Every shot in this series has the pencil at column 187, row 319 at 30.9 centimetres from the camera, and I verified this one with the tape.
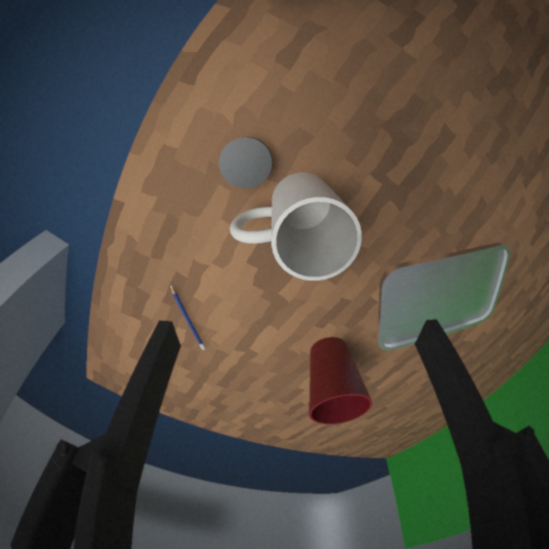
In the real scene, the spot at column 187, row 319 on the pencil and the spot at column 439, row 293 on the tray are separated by 33.4 centimetres, point to point.
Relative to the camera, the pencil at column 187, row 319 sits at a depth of 30.9 centimetres.
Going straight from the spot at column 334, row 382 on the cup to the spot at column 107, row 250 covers 30.6 centimetres.
